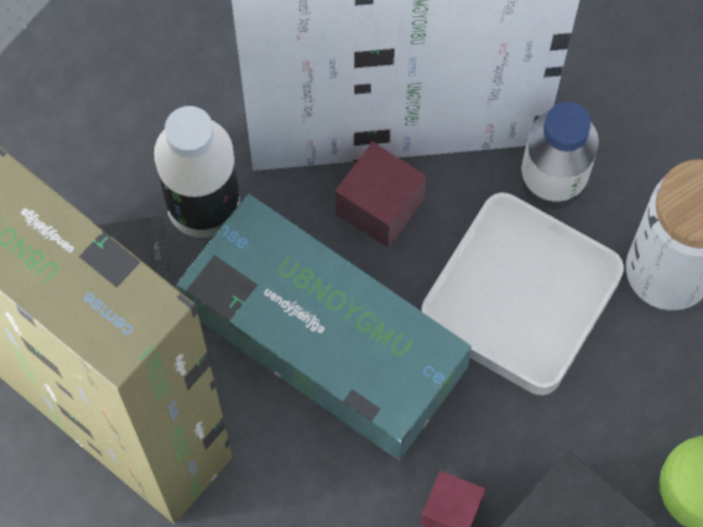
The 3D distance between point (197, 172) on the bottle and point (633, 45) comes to 0.347m.
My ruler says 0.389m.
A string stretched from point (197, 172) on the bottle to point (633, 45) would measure 0.389m.
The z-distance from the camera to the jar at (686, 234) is 1.305m.
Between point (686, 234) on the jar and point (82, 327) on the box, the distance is 0.457m.
